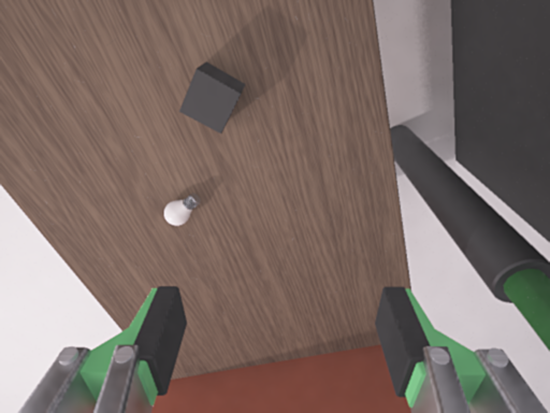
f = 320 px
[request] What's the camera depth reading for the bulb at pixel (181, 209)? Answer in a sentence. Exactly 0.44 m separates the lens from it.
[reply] That's 0.44 m.
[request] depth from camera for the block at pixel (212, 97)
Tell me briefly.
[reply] Depth: 0.341 m.
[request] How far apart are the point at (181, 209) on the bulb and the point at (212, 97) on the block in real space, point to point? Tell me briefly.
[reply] Straight line: 0.166 m.
